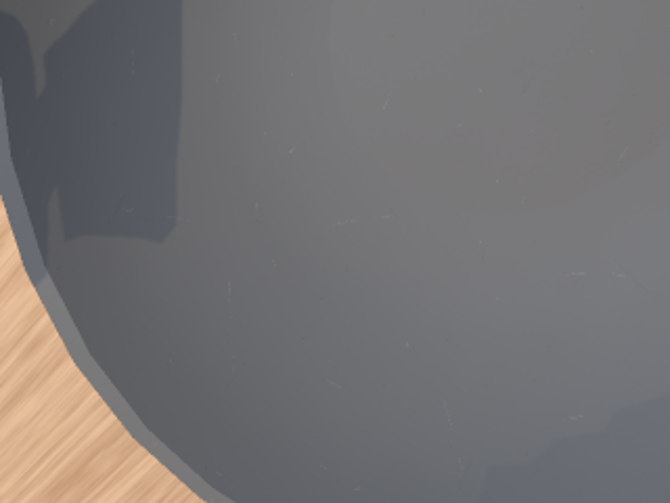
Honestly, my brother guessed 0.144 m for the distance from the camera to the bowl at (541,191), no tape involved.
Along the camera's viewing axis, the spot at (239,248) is 0.164 m out.
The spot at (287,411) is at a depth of 0.16 m.
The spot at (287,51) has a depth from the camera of 0.168 m.
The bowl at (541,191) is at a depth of 0.19 m.
